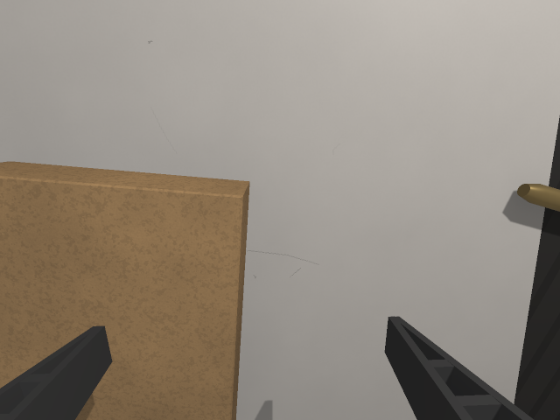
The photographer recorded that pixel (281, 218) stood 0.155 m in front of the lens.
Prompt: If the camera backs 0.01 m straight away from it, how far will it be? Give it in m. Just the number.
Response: 0.165

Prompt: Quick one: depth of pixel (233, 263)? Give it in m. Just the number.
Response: 0.125

